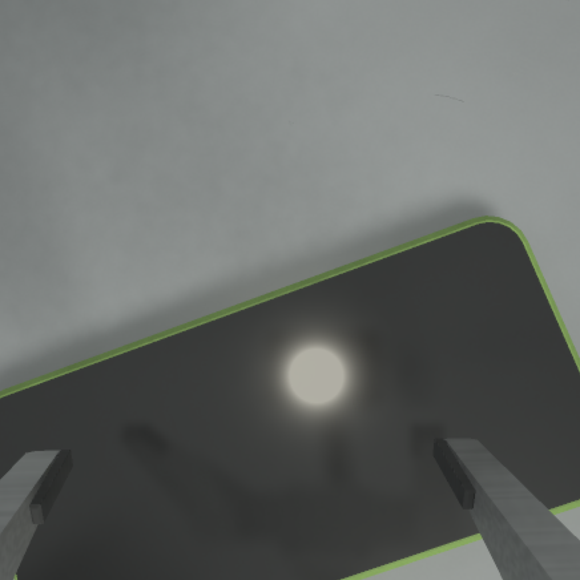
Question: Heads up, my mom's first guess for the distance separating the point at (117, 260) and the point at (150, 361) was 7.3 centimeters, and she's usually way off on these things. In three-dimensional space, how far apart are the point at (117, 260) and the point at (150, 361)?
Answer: 3.1 centimeters

